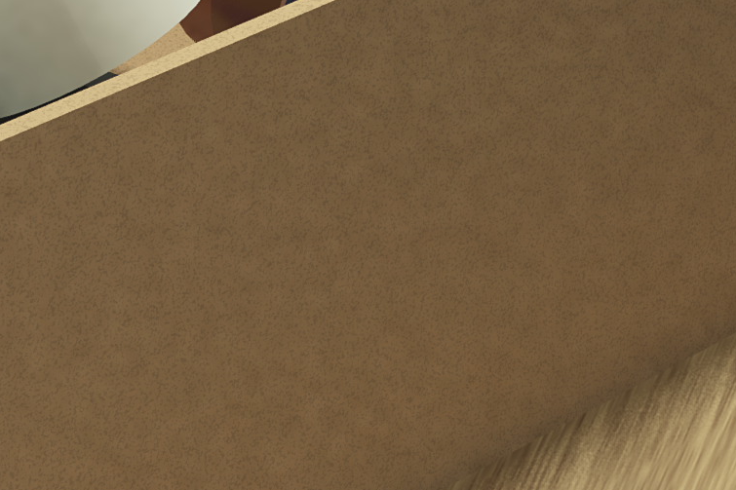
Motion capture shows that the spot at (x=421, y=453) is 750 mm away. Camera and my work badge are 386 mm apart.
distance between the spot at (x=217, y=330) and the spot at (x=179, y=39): 244 mm
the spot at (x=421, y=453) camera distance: 750 mm
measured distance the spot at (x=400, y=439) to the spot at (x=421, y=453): 8 mm
